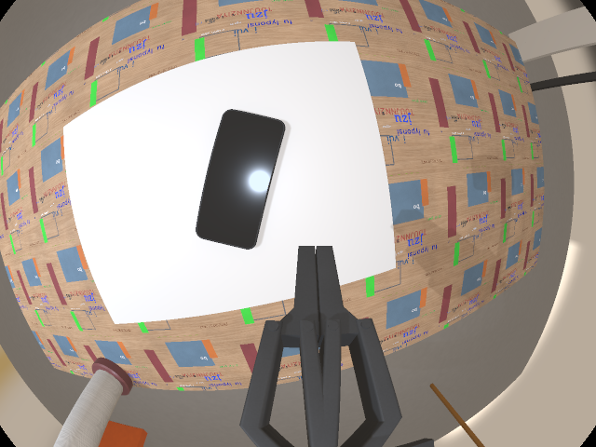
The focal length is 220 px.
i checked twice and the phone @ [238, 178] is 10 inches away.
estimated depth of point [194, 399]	47 inches
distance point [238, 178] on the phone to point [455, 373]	112 inches
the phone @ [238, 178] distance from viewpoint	10 inches
